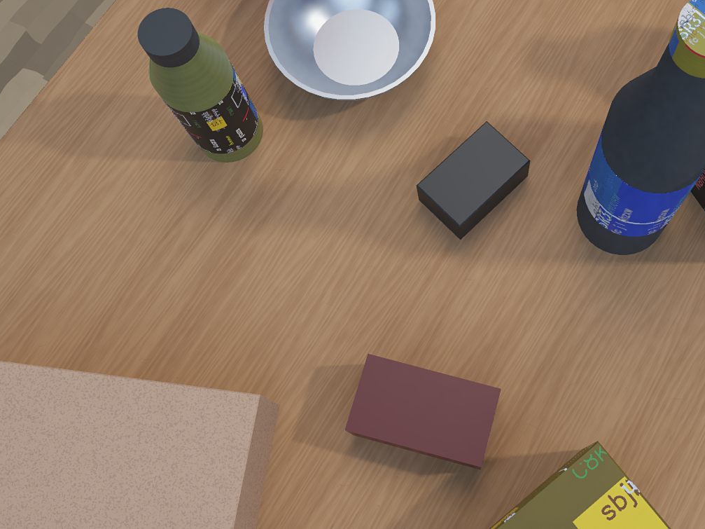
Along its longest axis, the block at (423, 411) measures 0.082 m.
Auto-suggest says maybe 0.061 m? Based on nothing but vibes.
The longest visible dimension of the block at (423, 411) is 0.082 m.
